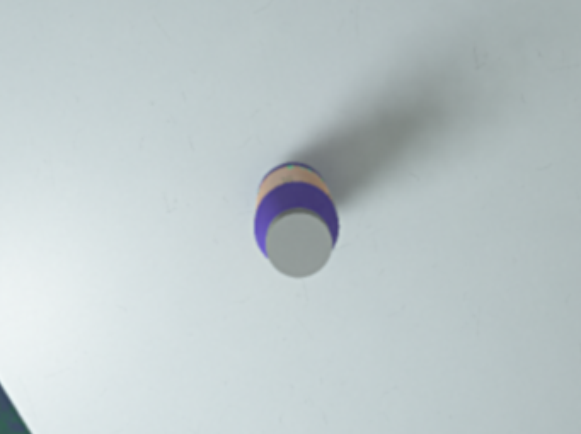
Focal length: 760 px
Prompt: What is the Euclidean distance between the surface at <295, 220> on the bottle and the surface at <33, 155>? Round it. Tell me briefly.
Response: roughly 20 centimeters

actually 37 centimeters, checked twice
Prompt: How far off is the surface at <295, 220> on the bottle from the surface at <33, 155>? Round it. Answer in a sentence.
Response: I get 37 centimeters.

